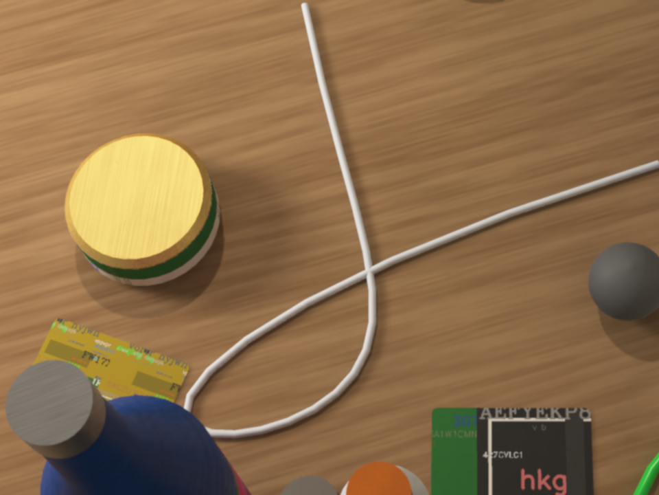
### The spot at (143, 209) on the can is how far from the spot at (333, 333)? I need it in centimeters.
Around 12.8 cm.

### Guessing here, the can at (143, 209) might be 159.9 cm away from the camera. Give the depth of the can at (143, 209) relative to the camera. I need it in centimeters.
Around 80.4 cm.

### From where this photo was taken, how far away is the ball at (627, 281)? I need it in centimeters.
Around 74.9 cm.

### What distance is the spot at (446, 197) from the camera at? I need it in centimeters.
Around 82.5 cm.

